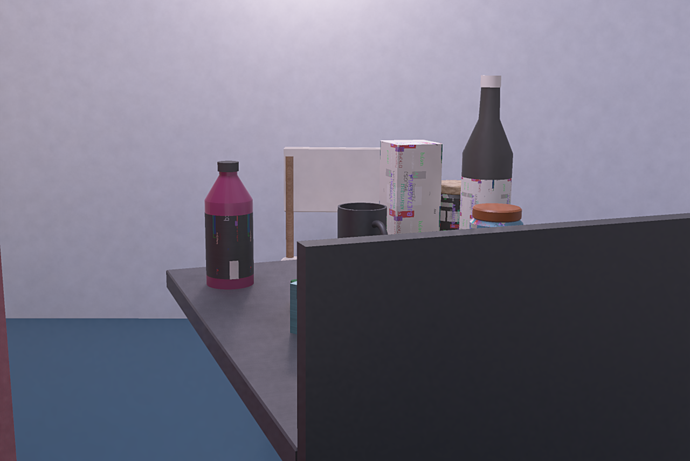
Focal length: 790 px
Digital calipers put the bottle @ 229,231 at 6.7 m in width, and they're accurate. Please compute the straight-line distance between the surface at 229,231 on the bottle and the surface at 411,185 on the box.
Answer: It's about 29.4 cm.
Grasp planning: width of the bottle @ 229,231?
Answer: I think there's been a mix-up: it looks like 6.7 cm, not 6.7 m.
